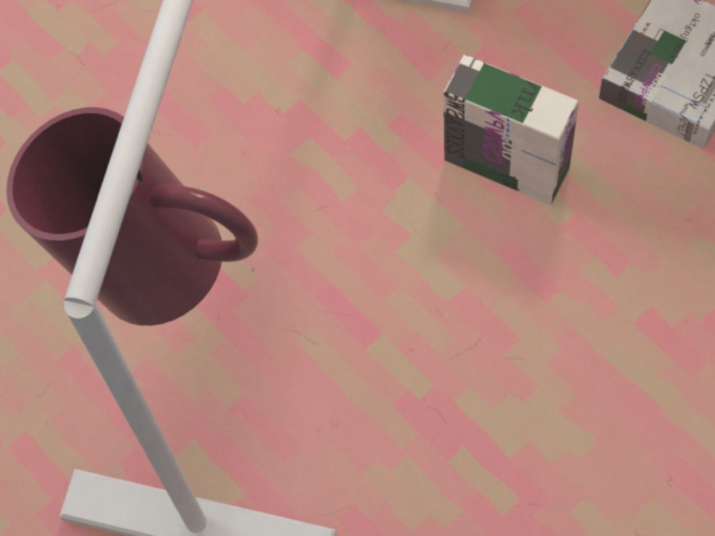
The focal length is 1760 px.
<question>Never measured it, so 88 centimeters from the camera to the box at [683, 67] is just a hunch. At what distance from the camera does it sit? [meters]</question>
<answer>1.1 meters</answer>
